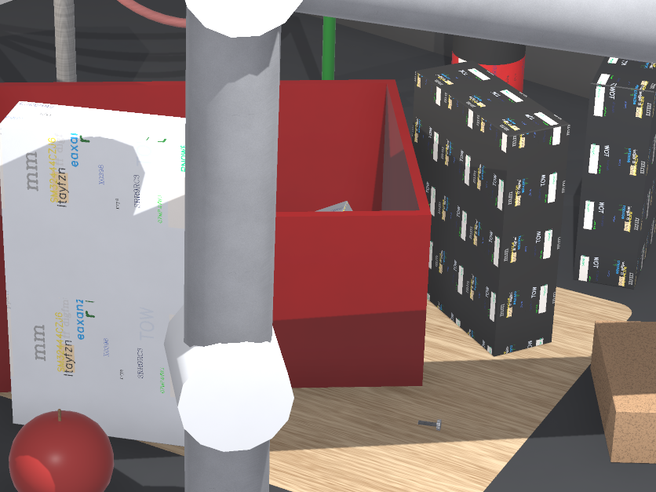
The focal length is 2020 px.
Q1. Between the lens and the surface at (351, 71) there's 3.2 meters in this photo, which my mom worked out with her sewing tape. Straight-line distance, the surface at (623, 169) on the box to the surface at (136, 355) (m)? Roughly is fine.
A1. About 0.7 meters

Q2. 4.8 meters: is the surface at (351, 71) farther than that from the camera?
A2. No

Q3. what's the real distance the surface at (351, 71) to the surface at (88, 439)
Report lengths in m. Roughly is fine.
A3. About 1.3 meters

